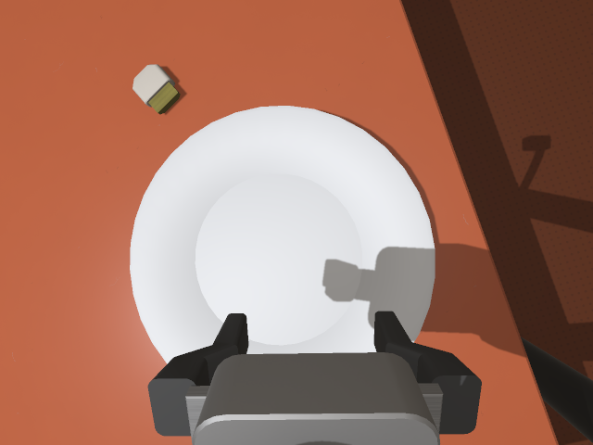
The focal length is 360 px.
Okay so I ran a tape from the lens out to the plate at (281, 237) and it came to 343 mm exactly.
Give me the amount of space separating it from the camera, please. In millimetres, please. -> 343 mm
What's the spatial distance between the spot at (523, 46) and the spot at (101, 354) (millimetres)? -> 1577 mm
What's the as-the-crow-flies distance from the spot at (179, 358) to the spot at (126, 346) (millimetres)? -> 237 mm
